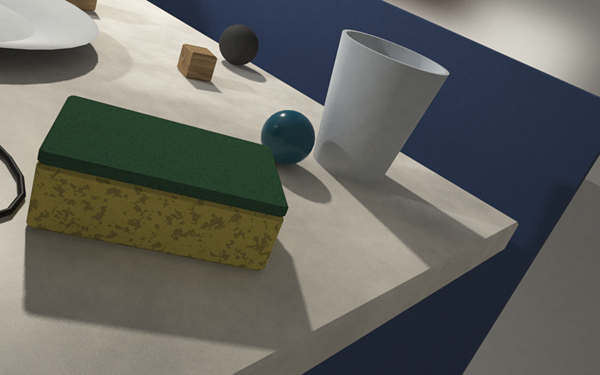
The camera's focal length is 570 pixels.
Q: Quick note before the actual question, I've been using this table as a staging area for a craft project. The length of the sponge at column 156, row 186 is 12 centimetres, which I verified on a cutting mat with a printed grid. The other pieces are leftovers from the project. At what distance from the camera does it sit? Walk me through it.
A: Physical size ≈ 12.0 cm (given)
Opposite edges: (37, 158), (288, 206)
Apparent size = √((288 - 37)² + (206 - 158)²) = 256 px
Distance = focal length × physical size / apparent size = 570 × 12.0 / 256 = 26.7 cm
